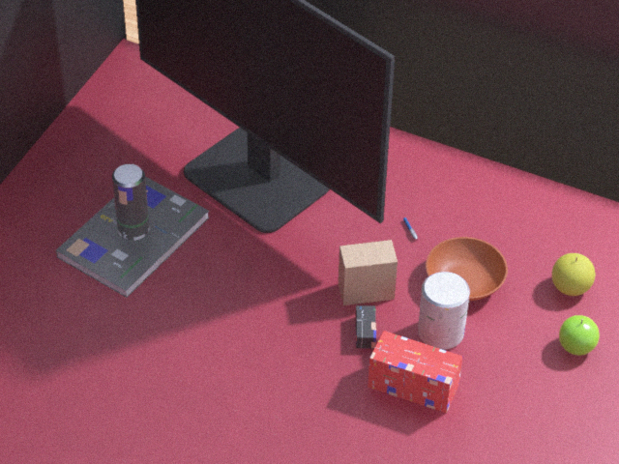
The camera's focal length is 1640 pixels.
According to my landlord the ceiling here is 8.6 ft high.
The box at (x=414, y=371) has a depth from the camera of 8.1 ft.
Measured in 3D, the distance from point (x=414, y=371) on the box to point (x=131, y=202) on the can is 1.8 ft.
